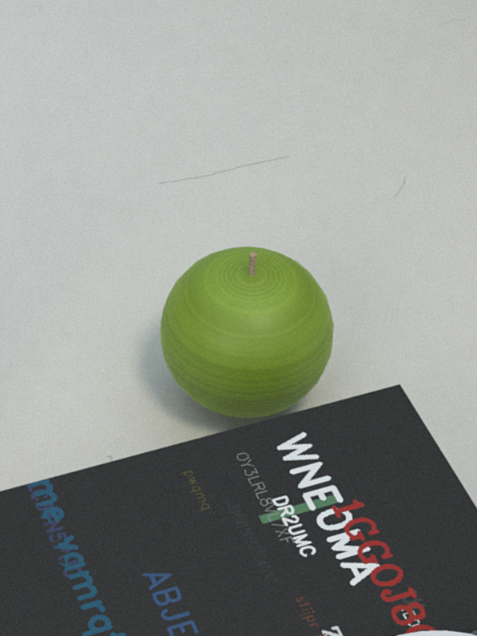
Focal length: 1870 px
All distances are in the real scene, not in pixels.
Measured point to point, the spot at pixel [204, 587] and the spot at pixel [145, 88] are 33.9 centimetres apart.
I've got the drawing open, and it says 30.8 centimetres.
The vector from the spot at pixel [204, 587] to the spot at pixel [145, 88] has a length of 30.8 centimetres.
